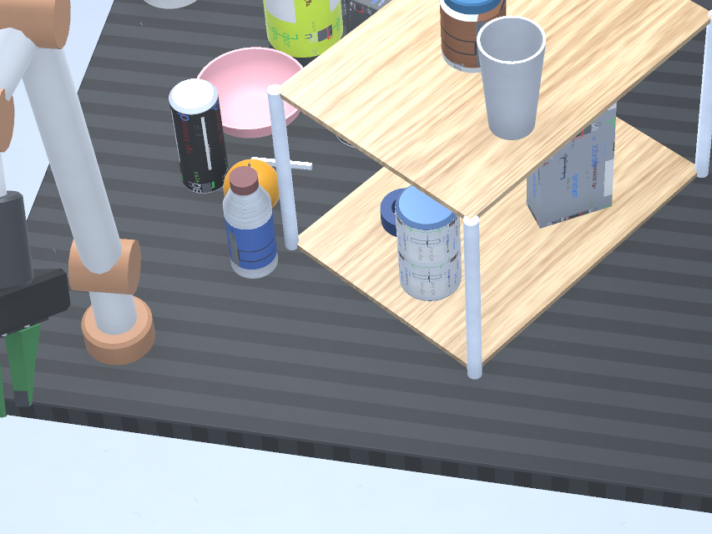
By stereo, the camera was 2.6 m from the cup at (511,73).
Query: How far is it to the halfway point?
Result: Going by the figure you gave, it's 1.3 m.
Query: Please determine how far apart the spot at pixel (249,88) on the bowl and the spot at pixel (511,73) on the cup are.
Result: It comes to 0.65 m.
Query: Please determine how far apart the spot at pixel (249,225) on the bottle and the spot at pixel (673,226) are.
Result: I get 0.55 m.
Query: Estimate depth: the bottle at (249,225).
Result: The depth is 2.88 m.
